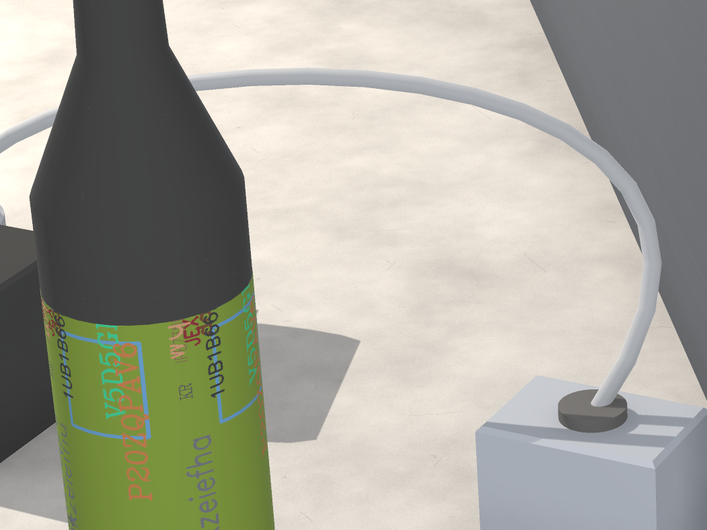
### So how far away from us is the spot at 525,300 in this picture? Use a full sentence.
Along the camera's viewing axis, the spot at 525,300 is 1332 mm out.

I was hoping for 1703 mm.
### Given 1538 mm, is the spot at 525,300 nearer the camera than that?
yes

